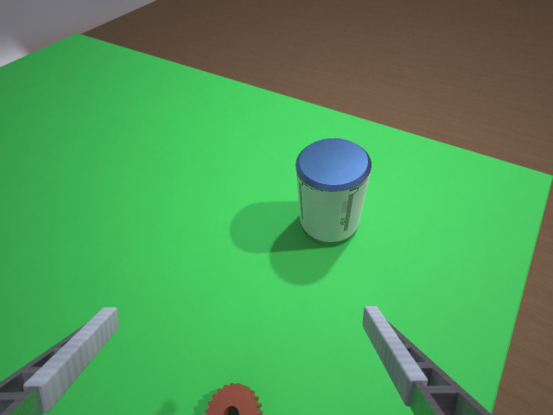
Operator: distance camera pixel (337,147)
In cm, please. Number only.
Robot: 27.5
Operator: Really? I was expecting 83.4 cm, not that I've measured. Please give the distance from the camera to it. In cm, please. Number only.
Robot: 27.5
